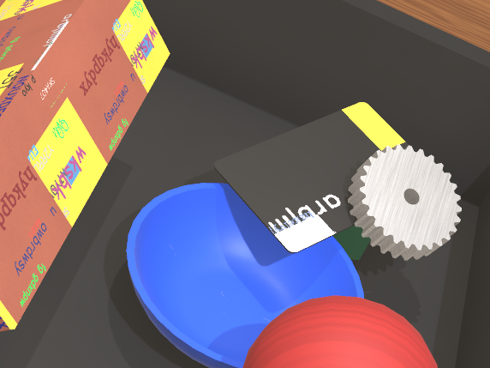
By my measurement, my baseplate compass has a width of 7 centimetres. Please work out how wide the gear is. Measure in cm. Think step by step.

Distance ≈ 46.1 cm
Endpoints: (364, 162), (445, 243)
Apparent span = √((445 - 364)² + (243 - 162)²) = 115 px
Focal length ≈ 1140 px
Real span = distance × apparent span / focal length = 46.1 × 115 / 1140 = 4.7 cm
